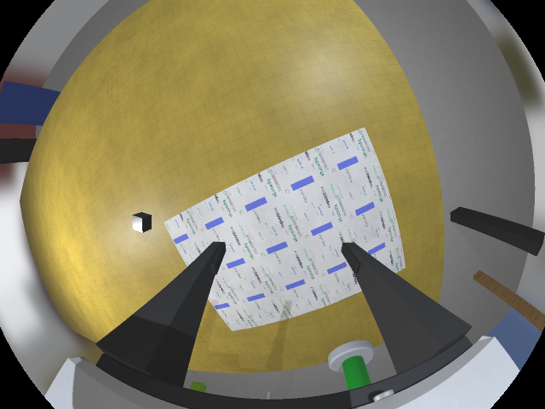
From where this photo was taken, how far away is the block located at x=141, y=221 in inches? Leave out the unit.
8.5
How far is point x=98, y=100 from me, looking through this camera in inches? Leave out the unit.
8.4
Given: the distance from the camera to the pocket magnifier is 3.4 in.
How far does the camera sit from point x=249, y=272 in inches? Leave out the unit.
9.3
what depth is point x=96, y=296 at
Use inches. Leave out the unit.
11.7
